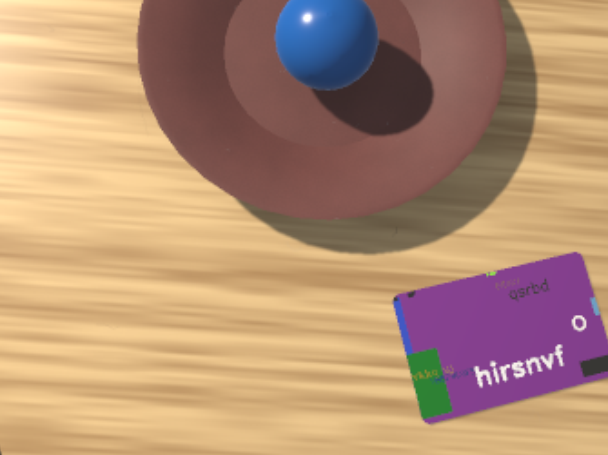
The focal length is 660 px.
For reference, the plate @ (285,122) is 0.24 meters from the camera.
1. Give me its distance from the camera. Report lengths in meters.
0.24 meters.
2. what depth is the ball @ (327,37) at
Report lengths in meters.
Roughly 0.209 meters.
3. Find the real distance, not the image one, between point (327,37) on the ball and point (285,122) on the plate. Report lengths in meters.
Roughly 0.041 meters.
